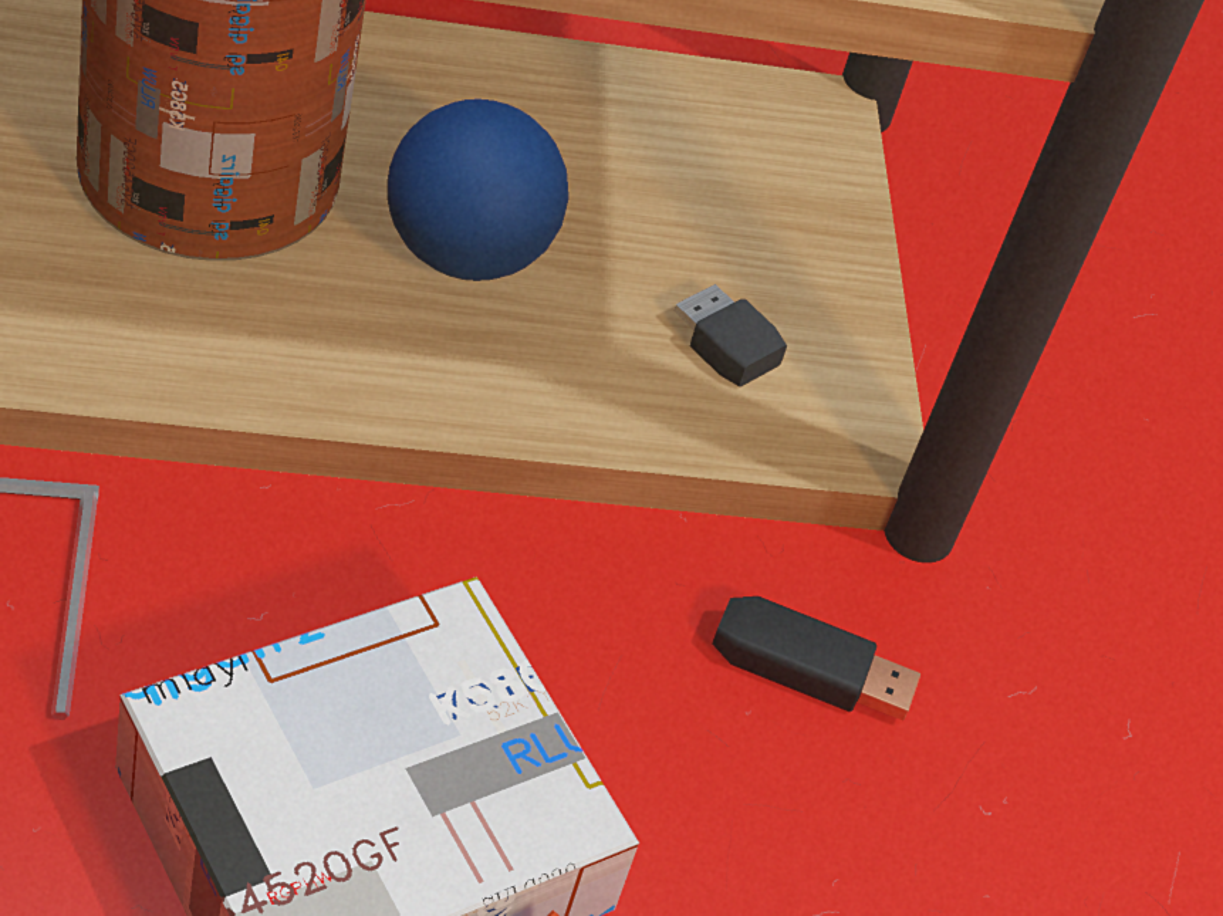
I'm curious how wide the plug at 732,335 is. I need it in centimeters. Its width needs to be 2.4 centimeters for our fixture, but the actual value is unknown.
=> 1.9 centimeters, roughly.
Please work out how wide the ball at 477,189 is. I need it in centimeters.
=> roughly 4.4 centimeters
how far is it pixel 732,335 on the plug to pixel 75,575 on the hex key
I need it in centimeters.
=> My estimate is 17.2 centimeters.
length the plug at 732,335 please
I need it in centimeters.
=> Around 2.8 centimeters, longest side.
